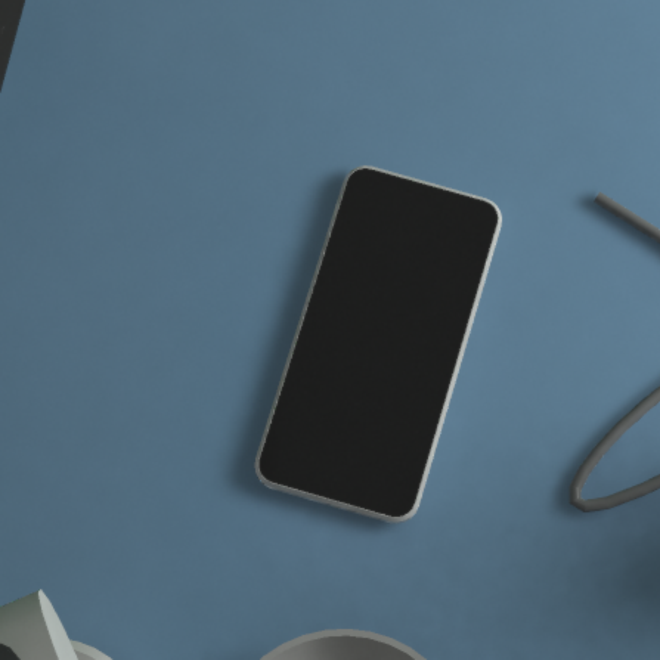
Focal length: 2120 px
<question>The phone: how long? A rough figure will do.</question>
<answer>0.16 meters</answer>
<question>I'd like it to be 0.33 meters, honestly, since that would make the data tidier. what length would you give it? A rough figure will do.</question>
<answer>0.16 meters</answer>
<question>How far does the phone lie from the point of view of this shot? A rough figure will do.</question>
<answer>0.98 meters</answer>
